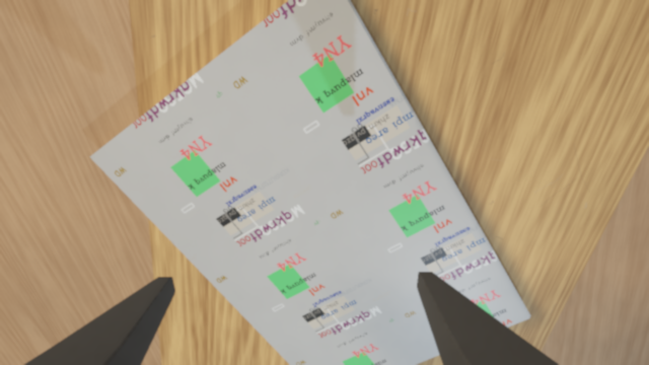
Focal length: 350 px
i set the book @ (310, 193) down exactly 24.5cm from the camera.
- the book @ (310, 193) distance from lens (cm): 24.5
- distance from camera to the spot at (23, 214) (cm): 28.1
